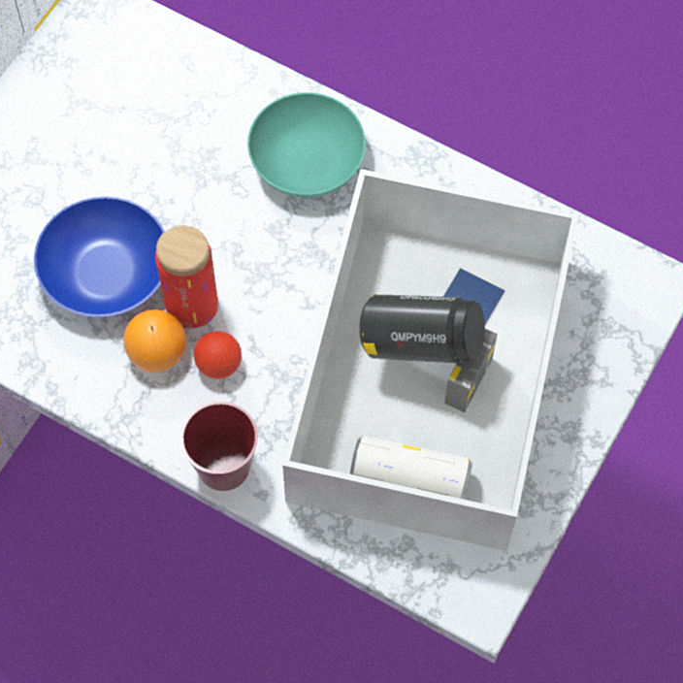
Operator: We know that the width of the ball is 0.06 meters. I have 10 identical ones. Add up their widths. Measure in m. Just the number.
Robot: 0.6
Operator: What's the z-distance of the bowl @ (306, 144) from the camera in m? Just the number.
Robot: 2.46
